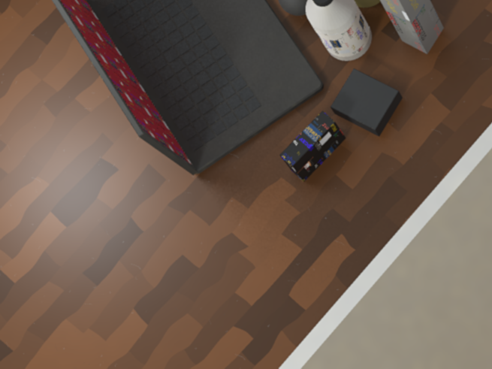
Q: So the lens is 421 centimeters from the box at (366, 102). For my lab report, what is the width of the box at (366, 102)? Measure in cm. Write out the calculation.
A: Depth ≈ 421.0 cm (your figure)
Edge pixels: (341, 89), (392, 115)
Span in pixels = √((392 - 341)² + (115 - 89)²) = 57 px
Focal length ≈ 2390 px
Real span = depth × span in pixels / focal length = 421.0 × 57 / 2390 = 10.0 cm
